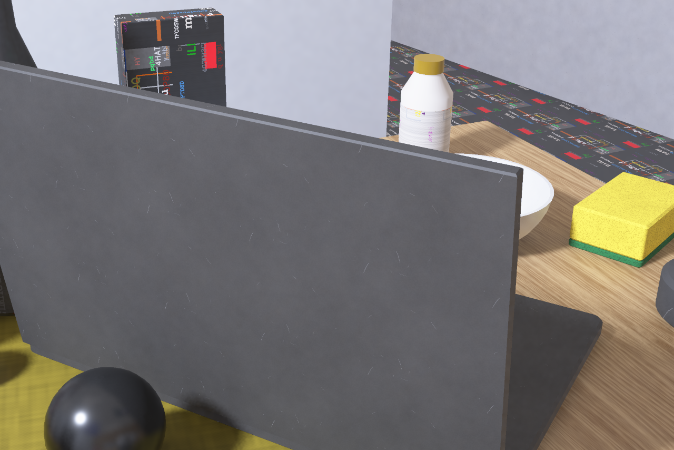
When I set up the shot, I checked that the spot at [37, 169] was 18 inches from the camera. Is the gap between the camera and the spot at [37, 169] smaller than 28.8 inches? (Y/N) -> Y
